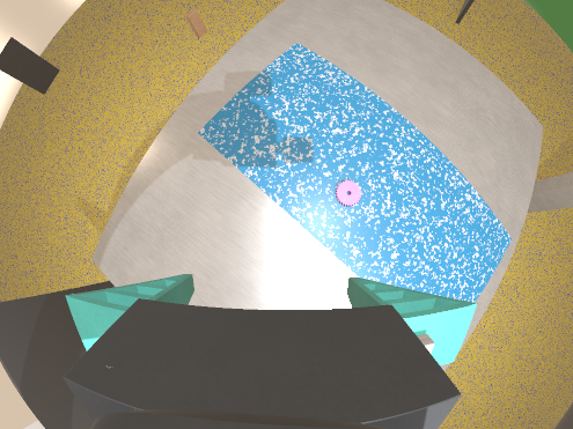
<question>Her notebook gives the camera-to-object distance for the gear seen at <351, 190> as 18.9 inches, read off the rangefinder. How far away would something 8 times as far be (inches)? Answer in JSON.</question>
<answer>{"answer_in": 151.2}</answer>
